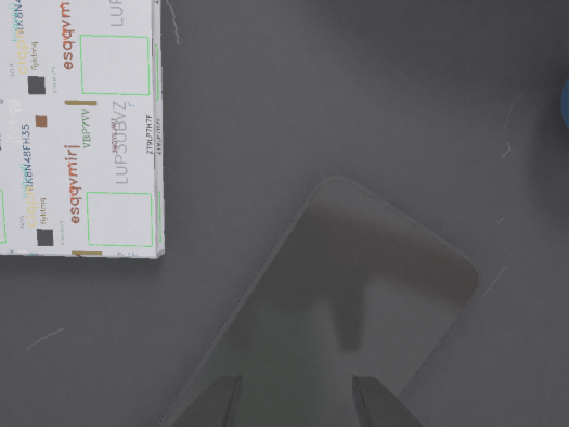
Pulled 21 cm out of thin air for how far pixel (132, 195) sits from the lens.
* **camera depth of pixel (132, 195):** 15 cm
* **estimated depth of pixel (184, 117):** 16 cm
